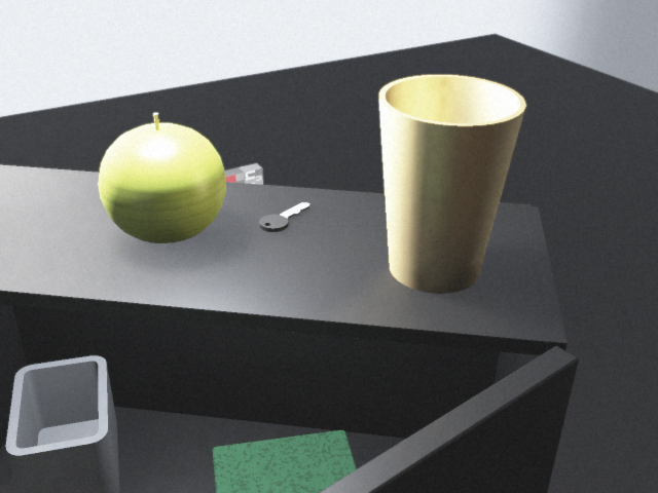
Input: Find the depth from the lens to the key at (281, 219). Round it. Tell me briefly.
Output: 0.5 m.
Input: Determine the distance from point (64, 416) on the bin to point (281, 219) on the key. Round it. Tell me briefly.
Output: Just about 0.3 m.
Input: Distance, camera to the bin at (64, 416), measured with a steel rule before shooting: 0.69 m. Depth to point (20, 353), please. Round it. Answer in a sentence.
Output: That's 0.69 m.
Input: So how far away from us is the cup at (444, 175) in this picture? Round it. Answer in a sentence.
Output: The camera is 0.41 m from the cup at (444, 175).
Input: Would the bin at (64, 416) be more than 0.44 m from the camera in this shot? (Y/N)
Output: Y.
